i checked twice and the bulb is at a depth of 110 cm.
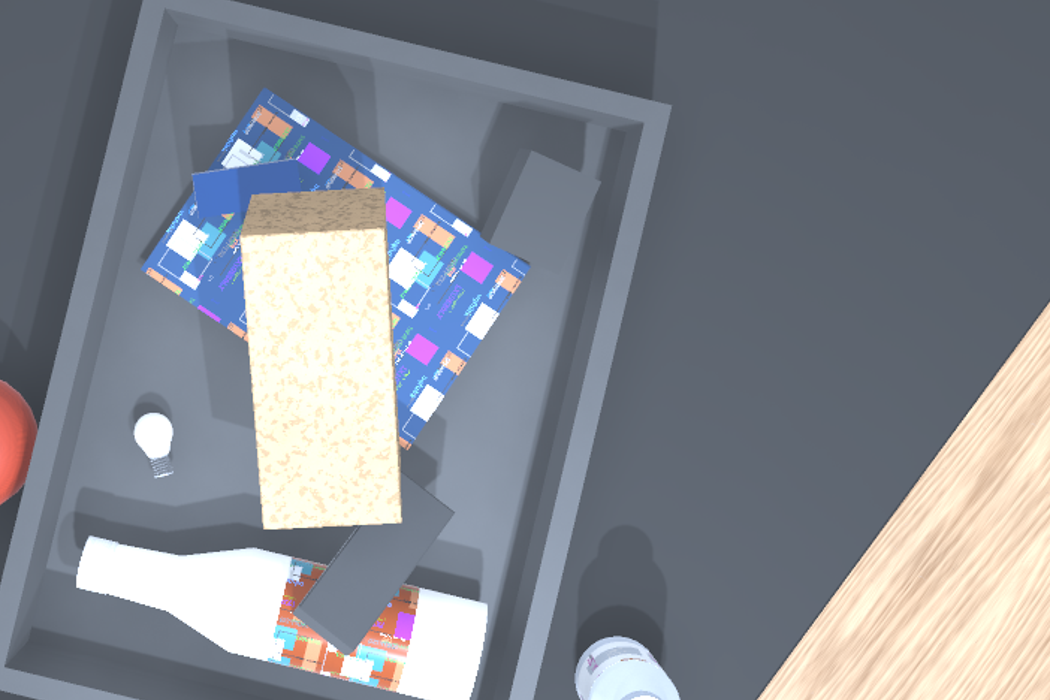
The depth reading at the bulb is 110 cm.
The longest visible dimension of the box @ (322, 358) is 18 cm.
